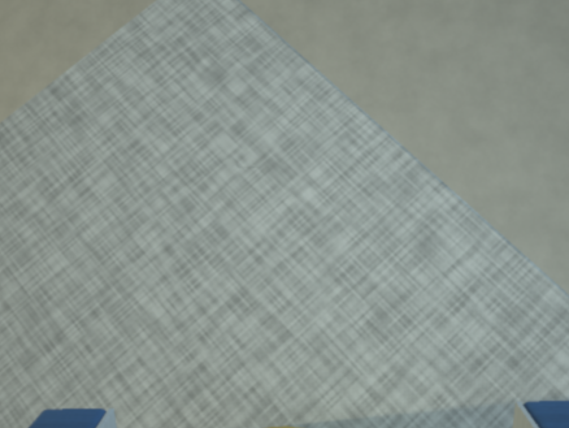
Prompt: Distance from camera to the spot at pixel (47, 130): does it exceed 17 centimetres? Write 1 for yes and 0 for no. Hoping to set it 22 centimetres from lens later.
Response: 1

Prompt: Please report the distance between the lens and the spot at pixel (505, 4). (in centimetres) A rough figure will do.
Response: Measured from the camera, the spot at pixel (505, 4) is 105 centimetres away.

